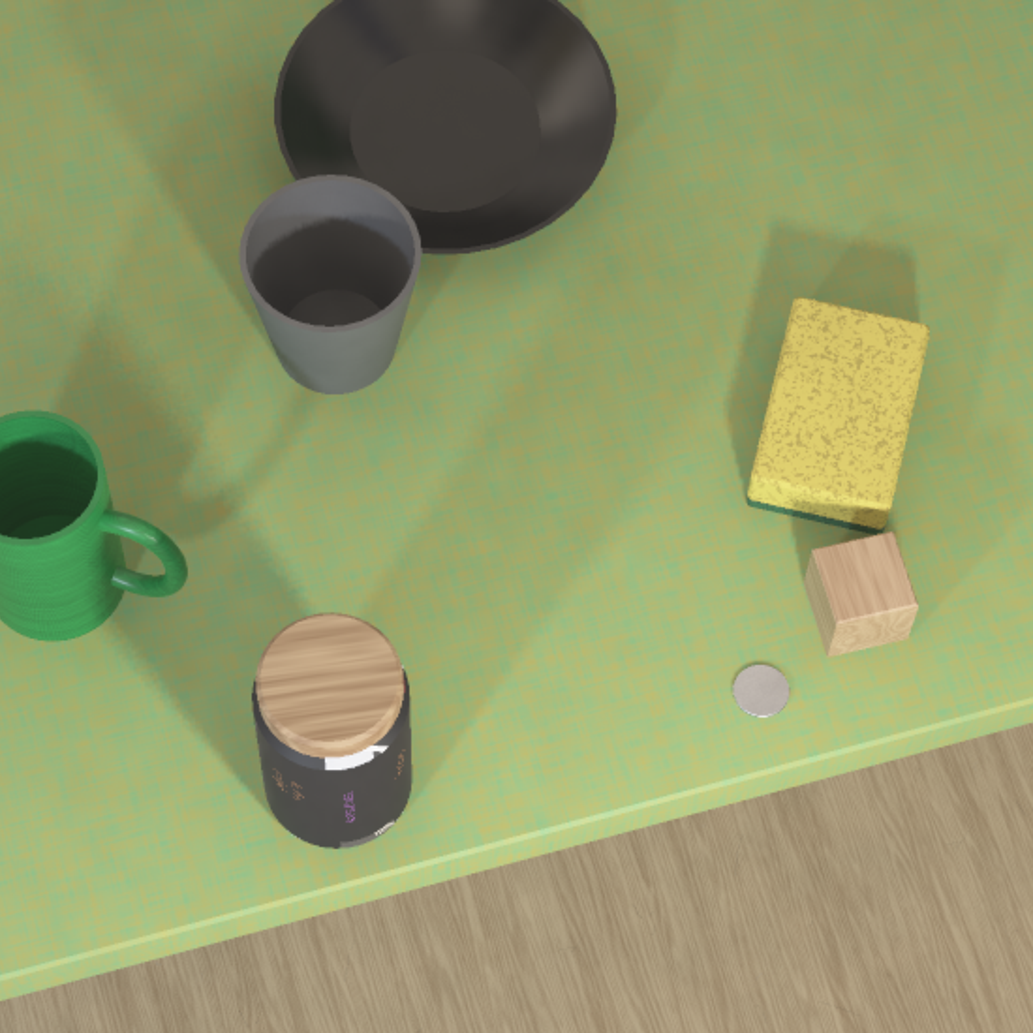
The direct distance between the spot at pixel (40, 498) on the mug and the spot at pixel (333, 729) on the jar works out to 0.23 m.
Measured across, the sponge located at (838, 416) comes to 0.06 m.
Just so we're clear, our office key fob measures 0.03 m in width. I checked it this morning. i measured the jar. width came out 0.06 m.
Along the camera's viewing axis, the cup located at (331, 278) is 1.37 m out.
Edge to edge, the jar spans 0.06 m.
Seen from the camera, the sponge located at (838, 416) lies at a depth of 1.33 m.
